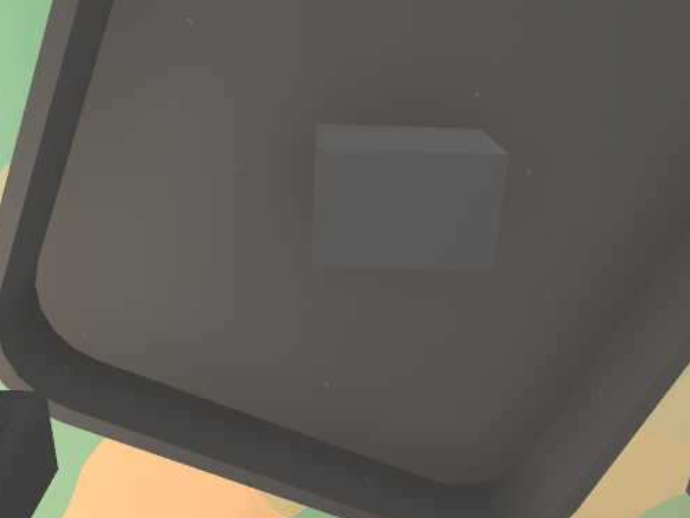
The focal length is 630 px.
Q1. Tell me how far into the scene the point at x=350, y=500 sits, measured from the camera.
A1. 28.2 centimeters.

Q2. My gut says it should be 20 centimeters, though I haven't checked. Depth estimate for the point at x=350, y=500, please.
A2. 28.2 centimeters.

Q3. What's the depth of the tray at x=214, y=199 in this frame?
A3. 26 centimeters.

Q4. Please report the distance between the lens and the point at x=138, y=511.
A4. 32.8 centimeters.

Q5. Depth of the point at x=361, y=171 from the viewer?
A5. 21.4 centimeters.

